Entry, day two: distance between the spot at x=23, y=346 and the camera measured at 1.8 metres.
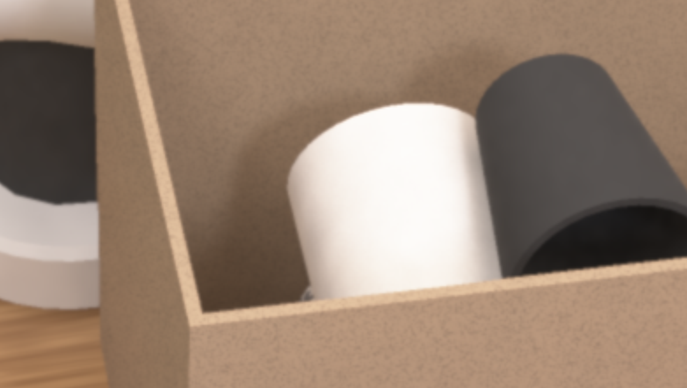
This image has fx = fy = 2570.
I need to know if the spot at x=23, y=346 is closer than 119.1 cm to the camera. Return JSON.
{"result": false}
